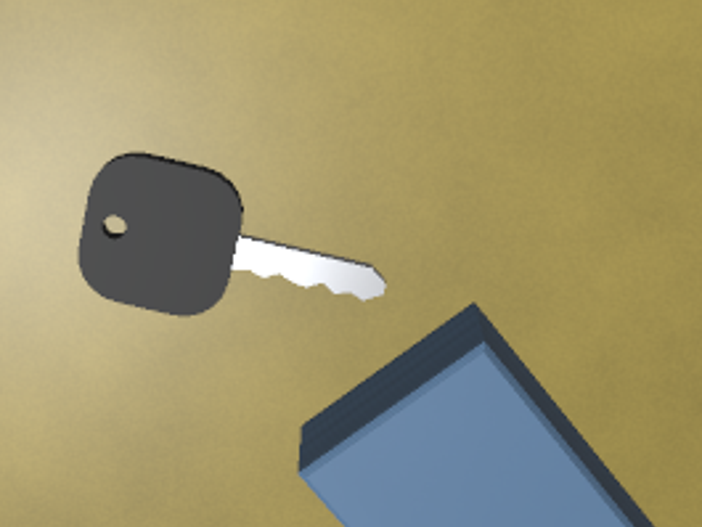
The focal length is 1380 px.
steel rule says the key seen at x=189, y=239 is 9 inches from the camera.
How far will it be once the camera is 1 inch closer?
8 inches
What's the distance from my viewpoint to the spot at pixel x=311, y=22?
8.7 inches
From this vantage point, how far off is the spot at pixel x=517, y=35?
8.7 inches
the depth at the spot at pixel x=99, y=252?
9 inches
